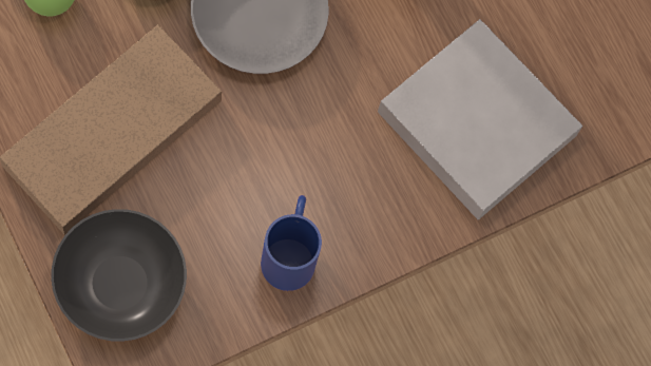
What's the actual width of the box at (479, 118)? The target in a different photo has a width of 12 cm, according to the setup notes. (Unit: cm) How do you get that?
Distance from the camera ≈ 233.9 cm
Edge pixels: (427, 62), (531, 174)
Apparent size = √((531 − 427)² + (174 − 62)²) = 153 px
Focal length ≈ 1930 px
True size = distance from the camera × apparent size ÷ focal length = 233.9 × 153 ÷ 1930 = 18.5 cm
